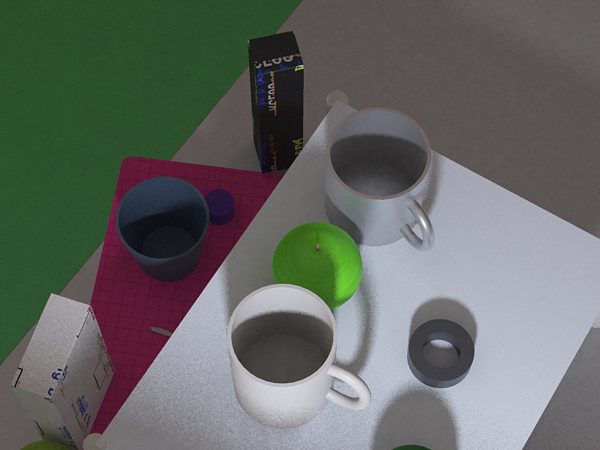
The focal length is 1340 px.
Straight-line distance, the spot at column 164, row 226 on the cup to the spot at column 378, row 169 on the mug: 25.9 centimetres.
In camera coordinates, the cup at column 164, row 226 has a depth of 136 centimetres.
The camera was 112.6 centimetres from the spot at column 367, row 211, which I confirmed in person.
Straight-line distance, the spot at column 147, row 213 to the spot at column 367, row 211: 29.2 centimetres.
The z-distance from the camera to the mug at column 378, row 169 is 121.7 centimetres.
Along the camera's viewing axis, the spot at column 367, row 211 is 112.6 centimetres out.
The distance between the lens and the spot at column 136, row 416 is 112.1 centimetres.
